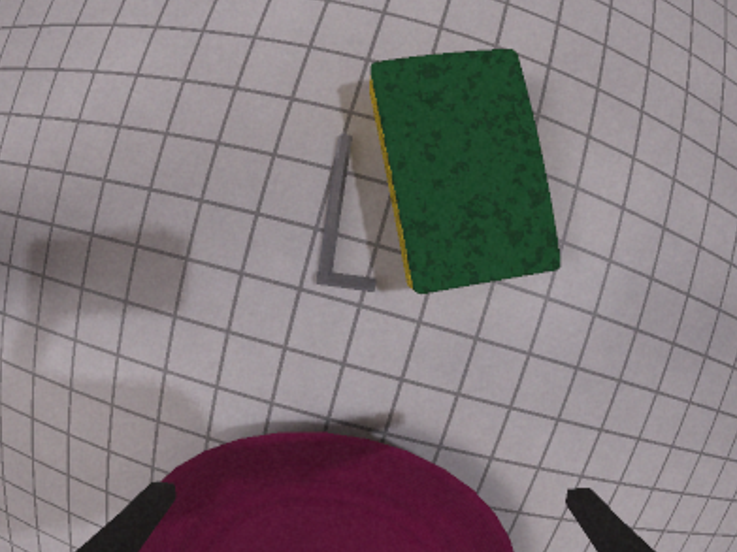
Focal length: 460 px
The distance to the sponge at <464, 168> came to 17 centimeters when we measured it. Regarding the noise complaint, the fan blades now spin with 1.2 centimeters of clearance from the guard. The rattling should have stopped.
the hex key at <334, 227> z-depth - 19.6 centimeters
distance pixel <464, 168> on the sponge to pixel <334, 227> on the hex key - 6.1 centimeters
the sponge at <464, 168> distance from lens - 17 centimeters
